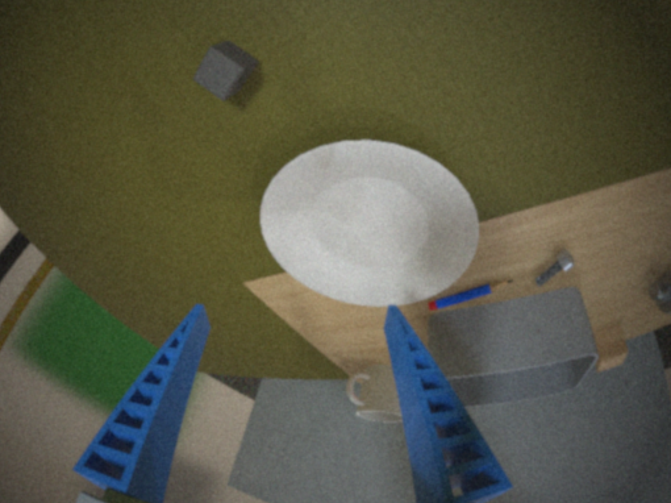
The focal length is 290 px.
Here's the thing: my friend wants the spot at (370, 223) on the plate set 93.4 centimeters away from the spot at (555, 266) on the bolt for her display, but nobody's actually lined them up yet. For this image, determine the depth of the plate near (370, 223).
~23.1 centimeters.
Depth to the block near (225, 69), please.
~13.5 centimeters.
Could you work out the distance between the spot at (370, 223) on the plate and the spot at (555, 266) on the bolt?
~17.6 centimeters.
